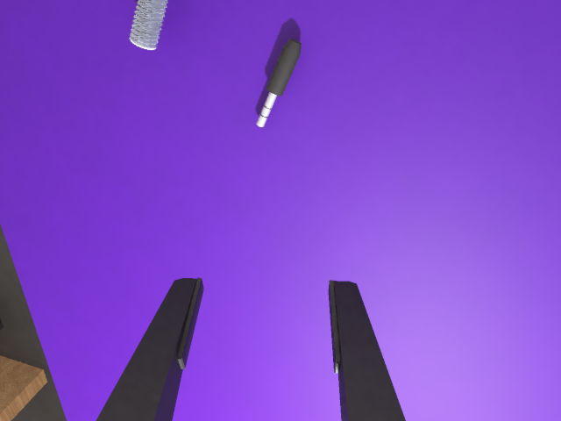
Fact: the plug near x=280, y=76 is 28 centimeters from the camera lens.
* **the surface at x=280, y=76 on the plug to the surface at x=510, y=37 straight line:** 14.6 centimeters
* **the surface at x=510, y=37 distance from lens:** 24.3 centimeters
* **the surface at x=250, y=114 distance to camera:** 31.3 centimeters
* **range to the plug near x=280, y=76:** 28 centimeters
